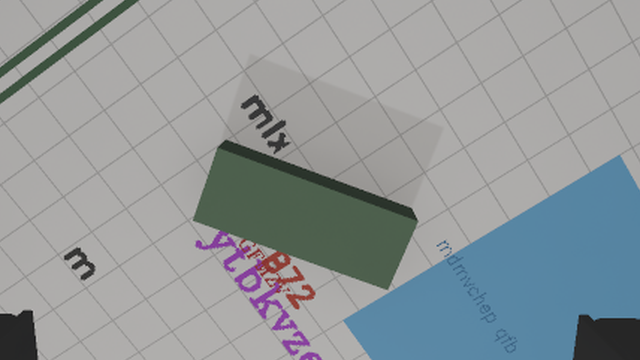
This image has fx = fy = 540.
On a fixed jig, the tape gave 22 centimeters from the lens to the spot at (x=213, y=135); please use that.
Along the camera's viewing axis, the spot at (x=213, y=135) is 22 centimeters out.
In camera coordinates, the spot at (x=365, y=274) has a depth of 22 centimeters.
